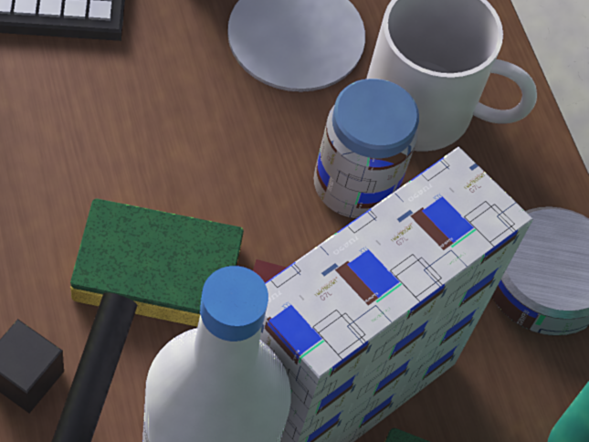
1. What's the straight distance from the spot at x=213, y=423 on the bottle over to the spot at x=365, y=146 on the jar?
About 287 mm, straight-line.
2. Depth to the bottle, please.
Approximately 697 mm.
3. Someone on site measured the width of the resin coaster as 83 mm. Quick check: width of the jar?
Roughly 59 mm.
